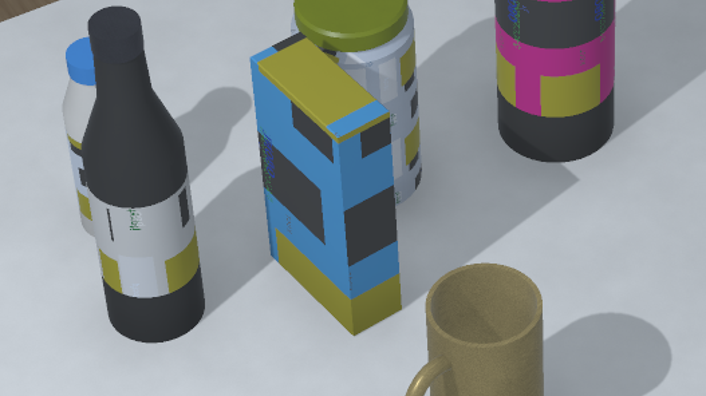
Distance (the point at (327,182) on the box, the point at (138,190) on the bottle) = 0.11 m.
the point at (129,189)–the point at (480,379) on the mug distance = 0.23 m.
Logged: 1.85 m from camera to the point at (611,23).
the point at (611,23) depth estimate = 1.85 m.
